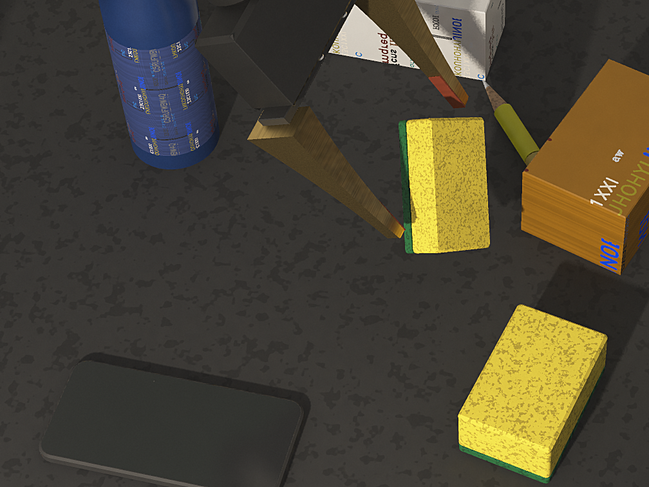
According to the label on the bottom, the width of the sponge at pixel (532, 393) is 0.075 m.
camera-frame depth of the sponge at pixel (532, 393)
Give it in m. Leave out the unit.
1.23
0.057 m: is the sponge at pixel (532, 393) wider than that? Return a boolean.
true
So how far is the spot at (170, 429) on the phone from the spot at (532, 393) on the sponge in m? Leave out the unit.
0.252
